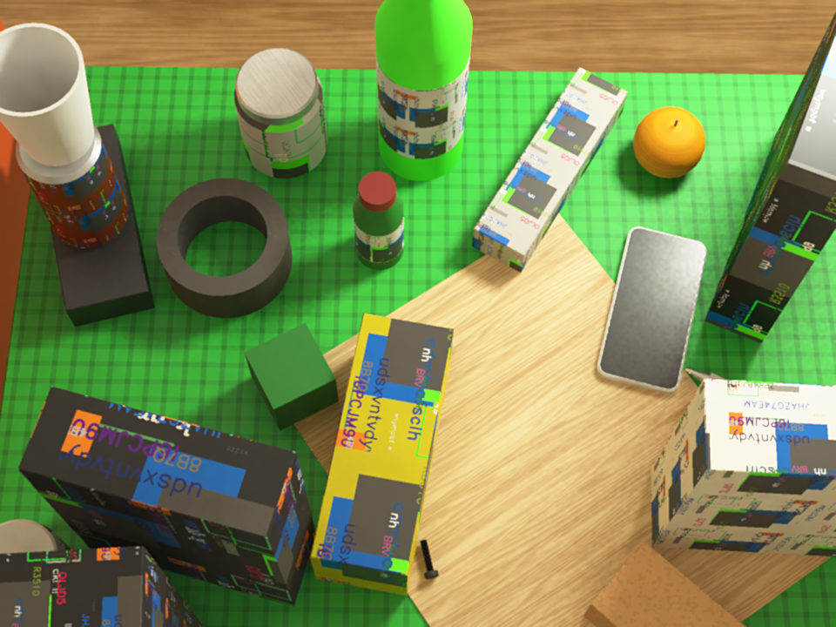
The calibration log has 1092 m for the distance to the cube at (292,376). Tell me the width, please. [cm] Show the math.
1092 m can't be right, so I'll go by the picture.
Distance ≈ 109.2 cm
Edges: (259, 392), (325, 360)
Apparent span = √((325 − 259)² + (392 − 360)²) = 73 px
Focal length ≈ 1370 px
Physical span = distance × apparent span / focal length = 109.2 × 73 / 1370 = 5.8 cm
